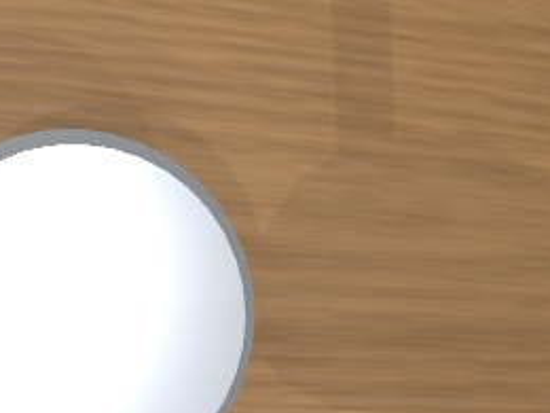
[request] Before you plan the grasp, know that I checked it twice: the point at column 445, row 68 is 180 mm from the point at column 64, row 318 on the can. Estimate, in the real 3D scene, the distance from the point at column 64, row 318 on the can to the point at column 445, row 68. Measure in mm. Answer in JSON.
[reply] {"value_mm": 180}
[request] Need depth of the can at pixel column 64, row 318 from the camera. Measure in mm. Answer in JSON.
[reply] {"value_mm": 226}
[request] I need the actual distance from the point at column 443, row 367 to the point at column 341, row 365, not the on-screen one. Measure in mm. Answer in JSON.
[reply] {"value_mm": 43}
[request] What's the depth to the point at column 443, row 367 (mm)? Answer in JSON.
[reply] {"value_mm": 324}
